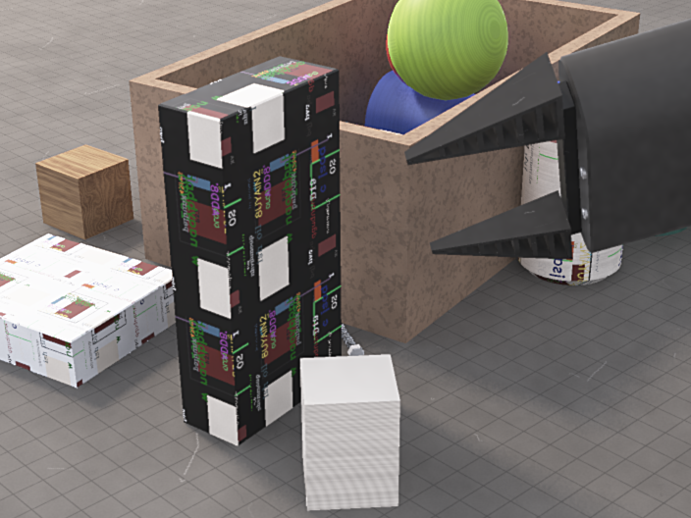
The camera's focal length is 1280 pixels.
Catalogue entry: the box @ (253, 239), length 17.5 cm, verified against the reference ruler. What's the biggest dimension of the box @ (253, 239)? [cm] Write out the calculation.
Real size ≈ 17.5 cm (your figure)
No estimate is needed, so the answer is 17.5 cm.
